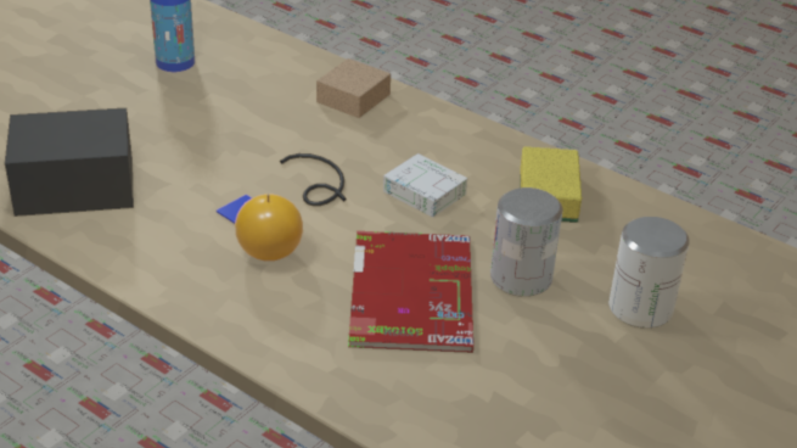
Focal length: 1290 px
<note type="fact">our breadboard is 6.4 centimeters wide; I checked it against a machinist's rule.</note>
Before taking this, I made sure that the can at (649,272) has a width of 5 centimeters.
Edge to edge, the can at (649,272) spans 5 centimeters.
